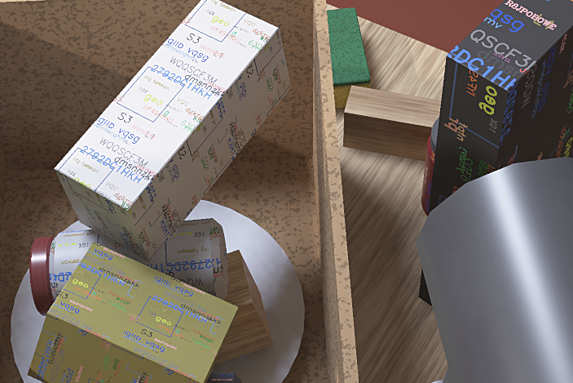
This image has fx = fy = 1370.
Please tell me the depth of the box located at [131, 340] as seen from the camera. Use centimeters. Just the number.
92.3
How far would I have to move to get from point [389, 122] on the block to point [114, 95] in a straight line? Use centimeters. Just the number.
24.8
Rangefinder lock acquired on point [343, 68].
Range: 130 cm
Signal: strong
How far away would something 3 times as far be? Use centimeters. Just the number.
390
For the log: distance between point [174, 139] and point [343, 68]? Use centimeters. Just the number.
35.3
